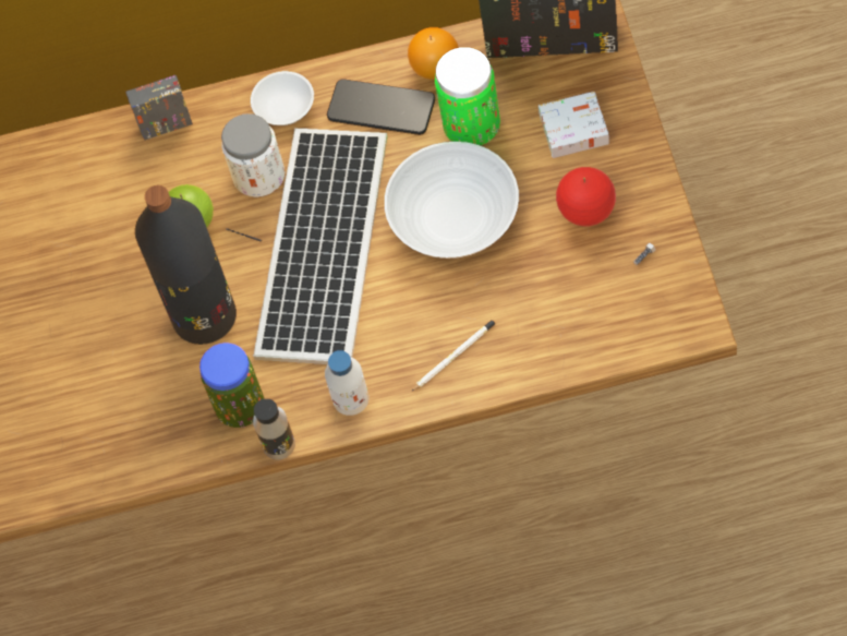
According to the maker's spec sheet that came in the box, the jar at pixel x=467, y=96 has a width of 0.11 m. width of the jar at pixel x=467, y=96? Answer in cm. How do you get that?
Actual span = 11.0 cm (from the question)
Answer: 11.0 cm
